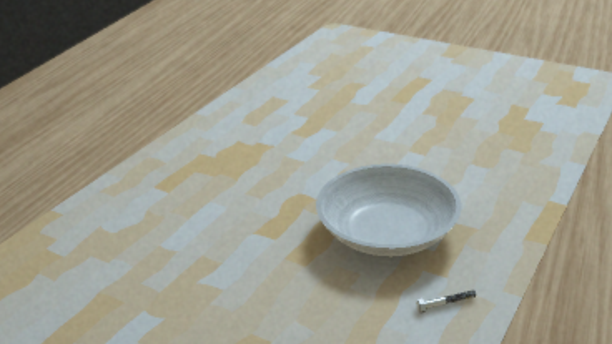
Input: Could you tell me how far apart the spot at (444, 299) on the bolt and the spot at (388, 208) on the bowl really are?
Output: Just about 3 in.
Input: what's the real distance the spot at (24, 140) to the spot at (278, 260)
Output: Approximately 10 in.
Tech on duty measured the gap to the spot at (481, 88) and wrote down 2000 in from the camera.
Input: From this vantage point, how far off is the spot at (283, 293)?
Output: It's 15 in away.
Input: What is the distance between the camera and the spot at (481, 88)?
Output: I think there's been a mix-up: it looks like 23 in, not 2000 in.
